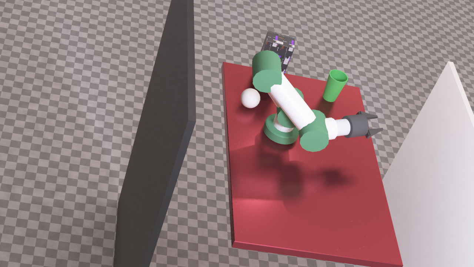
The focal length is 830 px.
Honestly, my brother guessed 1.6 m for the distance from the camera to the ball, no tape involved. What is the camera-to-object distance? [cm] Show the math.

Physical size ≈ 6.5 cm
Edges: (240, 98), (260, 98)
Size in the image = 260 - 240 = 20 px
Distance from the camera = focal length · physical size / size in the image = 830 · 6.5 / 20 = 269.8 cm
